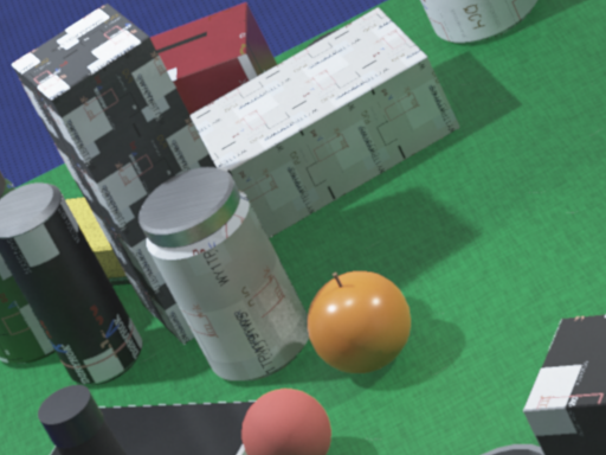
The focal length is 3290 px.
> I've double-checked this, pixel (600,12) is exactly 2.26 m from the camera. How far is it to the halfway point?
That comes to 1.13 m.
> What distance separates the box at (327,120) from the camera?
2.18 m.
